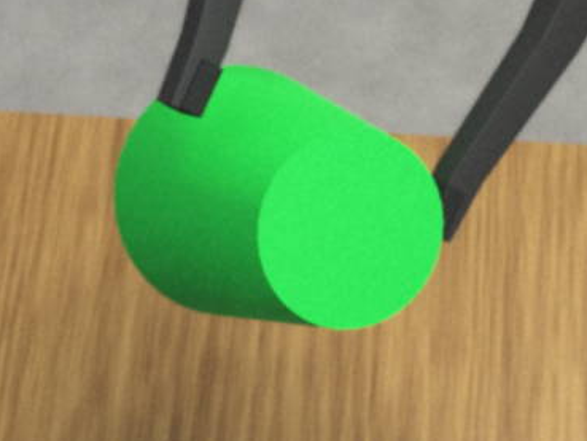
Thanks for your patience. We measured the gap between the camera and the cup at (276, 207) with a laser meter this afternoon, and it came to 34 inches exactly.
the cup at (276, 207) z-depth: 34 inches
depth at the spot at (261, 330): 56 inches
